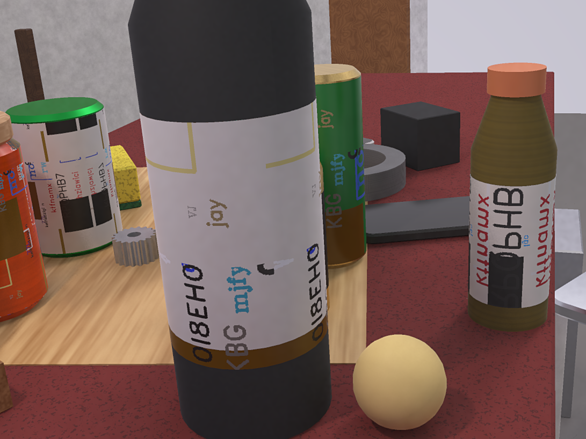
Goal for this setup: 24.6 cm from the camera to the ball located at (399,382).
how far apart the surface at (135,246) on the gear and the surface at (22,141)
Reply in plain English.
Roughly 11 cm in a straight line.
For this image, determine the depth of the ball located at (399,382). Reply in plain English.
Somewhere near 32.1 cm.
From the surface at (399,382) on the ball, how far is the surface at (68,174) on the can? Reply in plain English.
I'd say 32.1 cm.
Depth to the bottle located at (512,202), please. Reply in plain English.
Depth: 39.4 cm.
